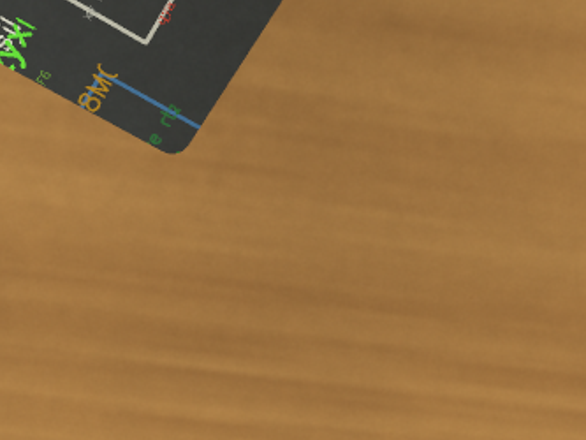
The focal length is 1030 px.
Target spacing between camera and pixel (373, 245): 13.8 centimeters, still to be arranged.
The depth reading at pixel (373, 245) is 19.2 centimeters.
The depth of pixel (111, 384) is 20.4 centimeters.
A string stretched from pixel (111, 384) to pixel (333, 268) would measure 5.1 centimeters.
